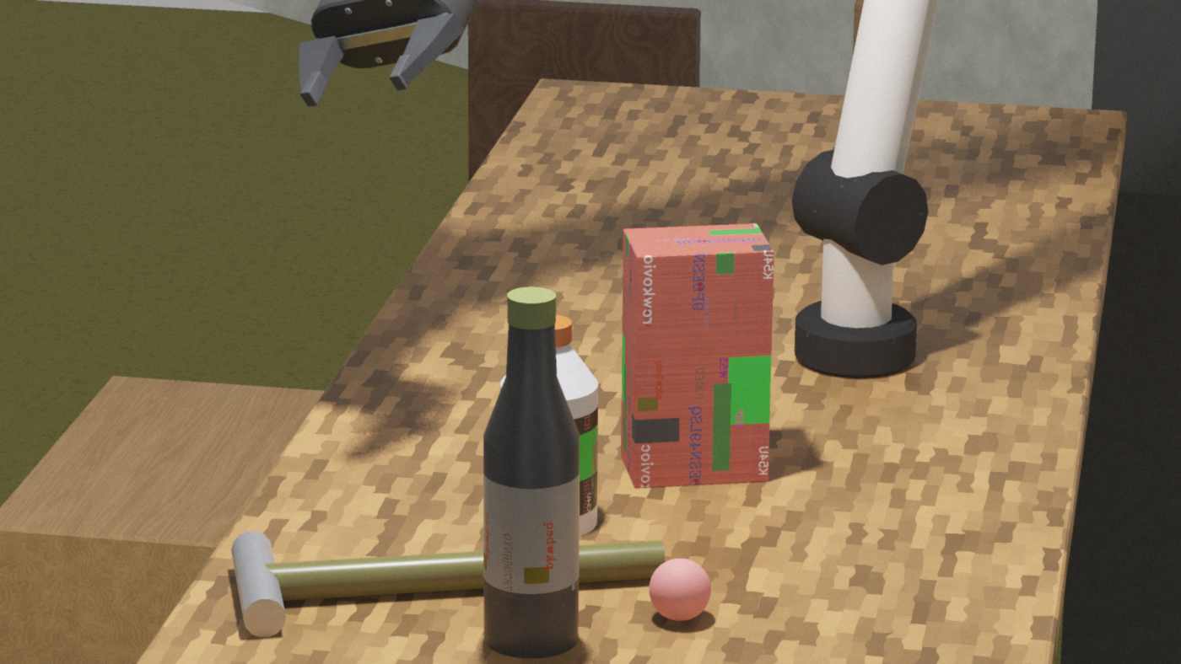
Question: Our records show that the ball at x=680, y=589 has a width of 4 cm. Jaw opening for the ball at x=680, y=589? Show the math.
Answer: True span = 4.0 cm (as stated)
There's nothing to calculate: the width is 4.0 cm.
